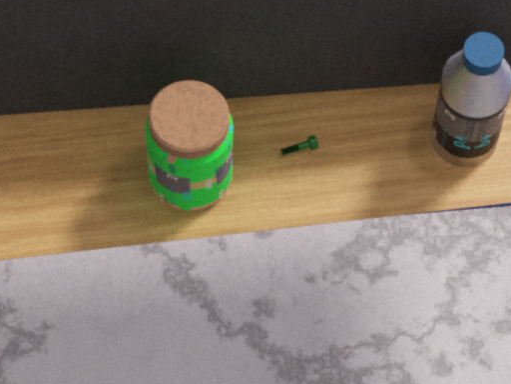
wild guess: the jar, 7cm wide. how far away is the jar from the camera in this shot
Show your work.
Physical size ≈ 6.4 cm
Endpoints: (147, 148), (232, 142)
Apparent size = √((232 - 147)² + (148 - 142)²) = 85 px
Focal length ≈ 2090 px
Distance = focal length × physical size / apparent size = 2090 × 6.4 / 85 = 157.4 cm
